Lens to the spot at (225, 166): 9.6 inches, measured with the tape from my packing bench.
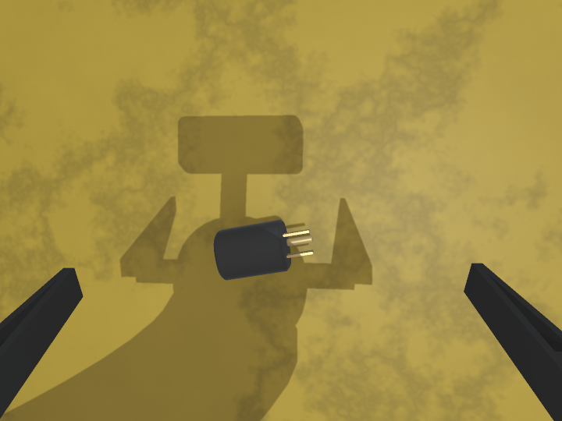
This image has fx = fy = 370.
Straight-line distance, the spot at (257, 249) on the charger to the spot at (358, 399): 4.9 inches.
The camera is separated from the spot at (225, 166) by 9.6 inches.
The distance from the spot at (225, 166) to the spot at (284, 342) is 4.9 inches.
